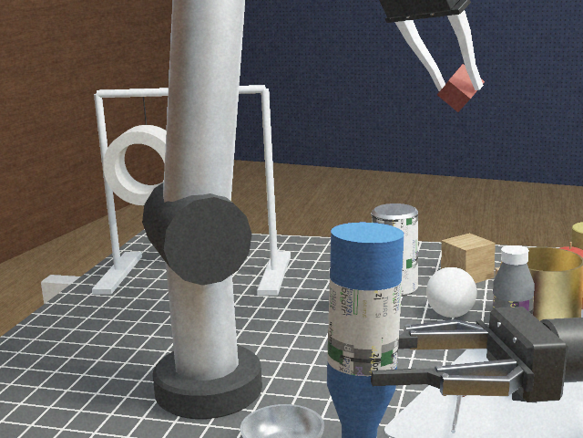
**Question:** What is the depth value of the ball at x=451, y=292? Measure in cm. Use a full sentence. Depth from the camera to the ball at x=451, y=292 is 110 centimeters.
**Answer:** The ball at x=451, y=292 has a depth from the camera of 110 centimeters.

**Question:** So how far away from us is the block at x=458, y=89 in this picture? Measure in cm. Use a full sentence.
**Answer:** The z-distance from the camera to the block at x=458, y=89 is 96.5 centimeters.

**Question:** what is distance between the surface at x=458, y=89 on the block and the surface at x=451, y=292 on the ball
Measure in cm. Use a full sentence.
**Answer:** The Euclidean distance from the surface at x=458, y=89 on the block to the surface at x=451, y=292 on the ball measures 28.2 centimeters.

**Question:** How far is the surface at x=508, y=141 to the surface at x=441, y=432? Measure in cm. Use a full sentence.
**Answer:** The segment joining the surface at x=508, y=141 and the surface at x=441, y=432 has a length of 374 centimeters.

